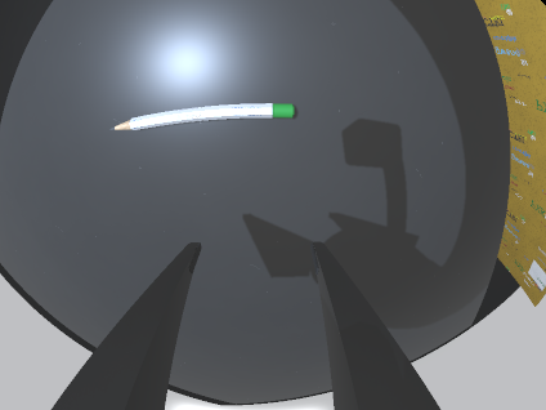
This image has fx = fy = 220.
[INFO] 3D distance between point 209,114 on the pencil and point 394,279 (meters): 0.254
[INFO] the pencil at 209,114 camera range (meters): 0.123
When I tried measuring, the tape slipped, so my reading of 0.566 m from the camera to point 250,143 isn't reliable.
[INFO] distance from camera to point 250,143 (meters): 0.143
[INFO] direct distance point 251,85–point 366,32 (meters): 0.087
